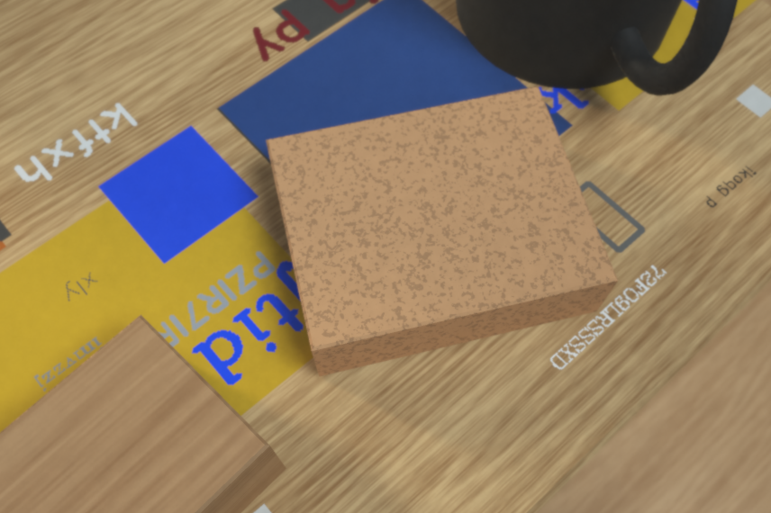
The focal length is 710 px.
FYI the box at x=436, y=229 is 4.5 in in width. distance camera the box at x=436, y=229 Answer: 10.6 in
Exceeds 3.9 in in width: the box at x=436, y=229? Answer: Yes
